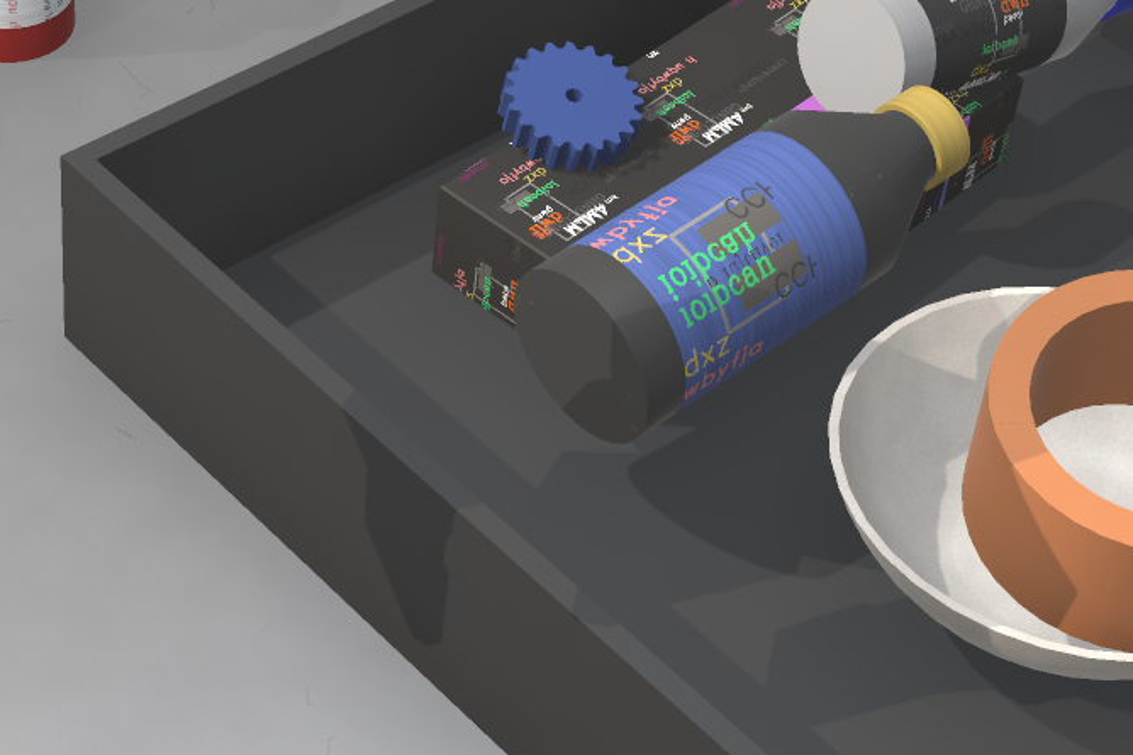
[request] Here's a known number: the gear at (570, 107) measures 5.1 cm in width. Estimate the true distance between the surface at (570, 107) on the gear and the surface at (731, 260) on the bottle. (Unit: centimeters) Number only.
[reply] 13.7
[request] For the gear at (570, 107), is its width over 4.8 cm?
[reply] Yes
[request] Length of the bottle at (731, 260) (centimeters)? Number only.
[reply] 17.3
